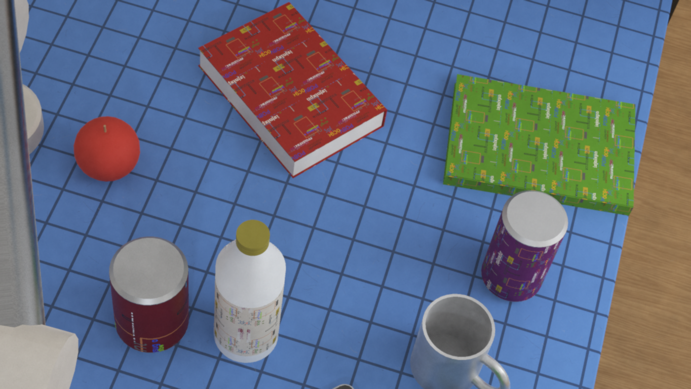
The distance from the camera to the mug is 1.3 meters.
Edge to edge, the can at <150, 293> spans 0.069 meters.
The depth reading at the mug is 1.3 meters.
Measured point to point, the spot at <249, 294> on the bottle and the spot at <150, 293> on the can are 0.094 meters apart.
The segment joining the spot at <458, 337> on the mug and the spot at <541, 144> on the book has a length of 0.253 meters.
